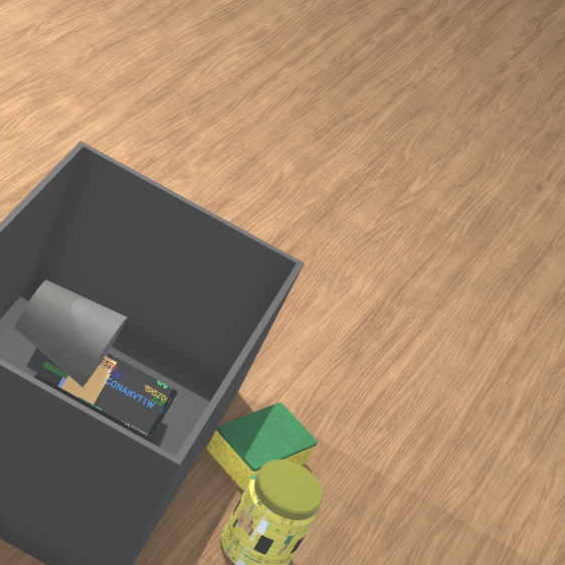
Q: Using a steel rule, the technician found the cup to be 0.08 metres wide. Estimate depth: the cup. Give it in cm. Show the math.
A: Real span = 8.0 cm (from the question)
Edges: (28, 301), (105, 352)
Span in the image = √((105 - 28)² + (352 - 301)²) = 92 px
Focal length ≈ 1520 px
Depth = focal length · real span / span in the image = 1520 · 8.0 / 92 = 132.2 cm
